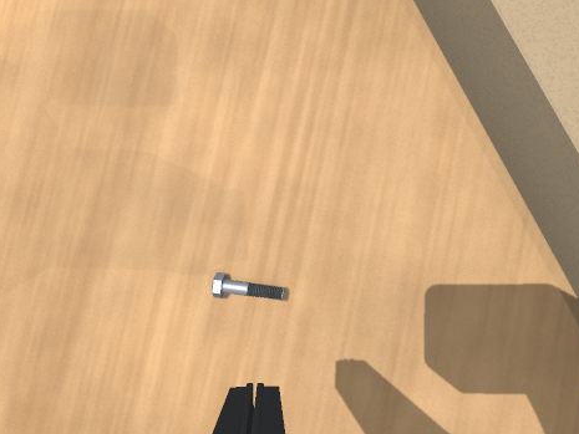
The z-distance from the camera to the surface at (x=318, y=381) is 17.8 centimetres.
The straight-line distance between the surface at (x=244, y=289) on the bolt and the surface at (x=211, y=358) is 3.6 centimetres.
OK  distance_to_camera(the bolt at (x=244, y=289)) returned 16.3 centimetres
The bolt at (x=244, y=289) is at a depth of 16.3 centimetres.
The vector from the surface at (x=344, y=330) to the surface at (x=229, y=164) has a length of 8.2 centimetres.
